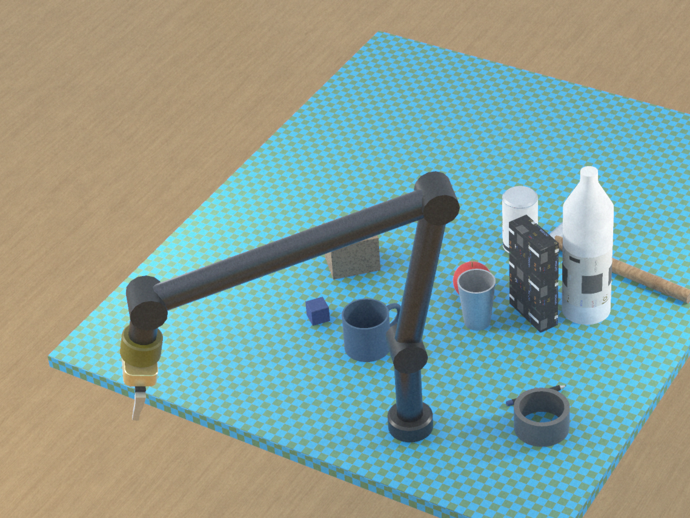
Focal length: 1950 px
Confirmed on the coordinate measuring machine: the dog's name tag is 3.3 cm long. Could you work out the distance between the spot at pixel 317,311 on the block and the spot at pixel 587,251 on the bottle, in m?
0.5
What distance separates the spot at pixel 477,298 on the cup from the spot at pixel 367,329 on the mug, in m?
0.21
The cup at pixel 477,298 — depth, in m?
3.45
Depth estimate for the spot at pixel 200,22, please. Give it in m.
6.11
